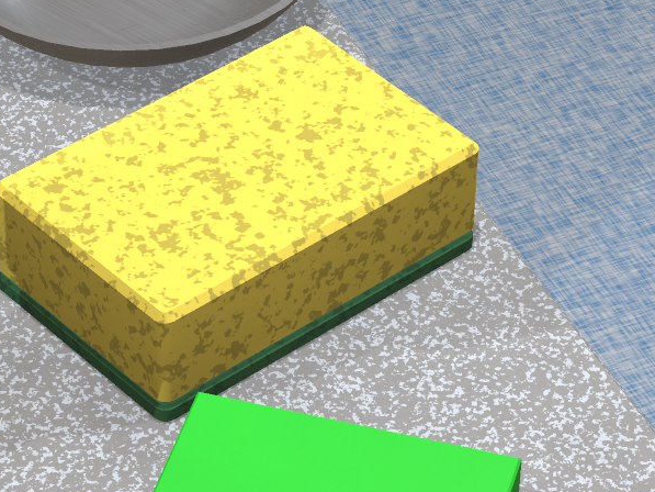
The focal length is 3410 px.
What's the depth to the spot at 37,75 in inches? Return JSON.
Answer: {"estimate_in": 40}
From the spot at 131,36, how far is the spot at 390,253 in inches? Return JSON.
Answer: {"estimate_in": 5.4}
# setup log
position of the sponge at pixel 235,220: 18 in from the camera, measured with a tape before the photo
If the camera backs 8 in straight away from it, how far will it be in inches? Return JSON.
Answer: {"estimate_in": 26}
